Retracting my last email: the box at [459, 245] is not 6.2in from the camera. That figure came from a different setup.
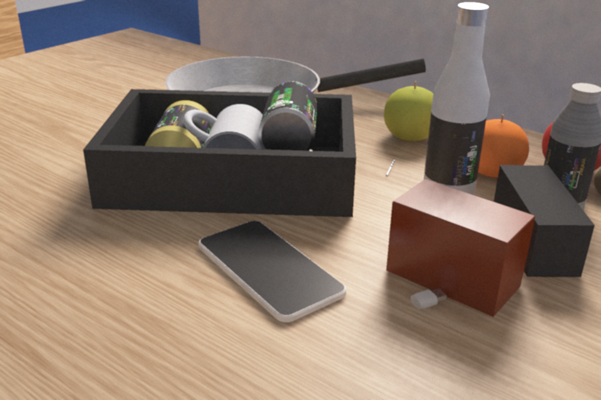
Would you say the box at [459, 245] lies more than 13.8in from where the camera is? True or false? True
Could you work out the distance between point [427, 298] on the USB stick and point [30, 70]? 35.9in
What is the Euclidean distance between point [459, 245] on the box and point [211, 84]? 25.5in
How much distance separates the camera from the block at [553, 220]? 25.2in
